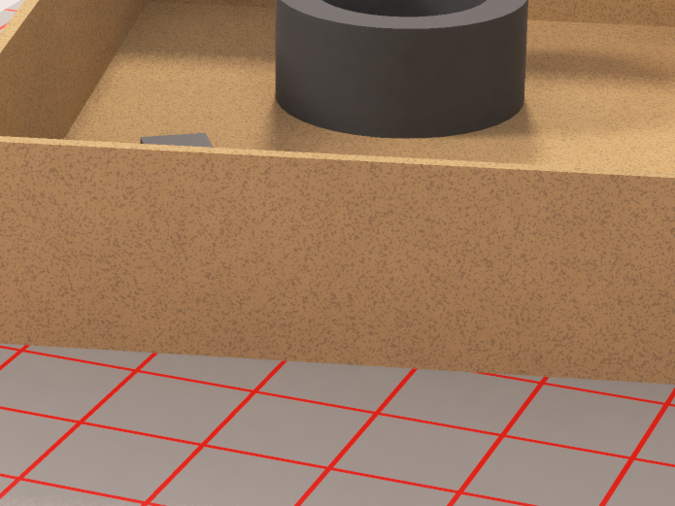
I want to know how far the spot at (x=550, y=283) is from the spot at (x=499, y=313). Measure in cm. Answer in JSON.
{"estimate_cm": 2.1}
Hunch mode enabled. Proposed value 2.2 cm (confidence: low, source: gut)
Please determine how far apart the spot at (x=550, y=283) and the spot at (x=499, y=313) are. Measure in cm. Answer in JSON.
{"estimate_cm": 2.1}
